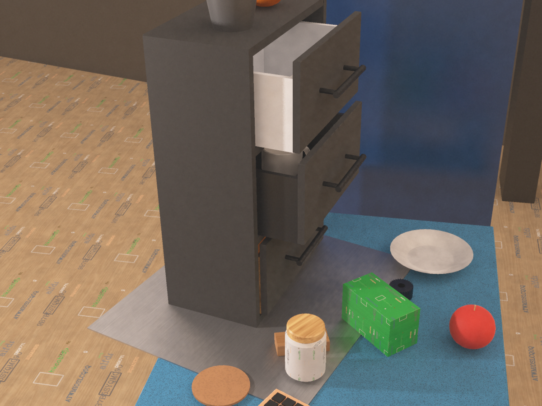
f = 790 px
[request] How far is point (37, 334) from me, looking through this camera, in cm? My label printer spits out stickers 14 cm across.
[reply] 287
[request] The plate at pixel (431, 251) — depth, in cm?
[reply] 157
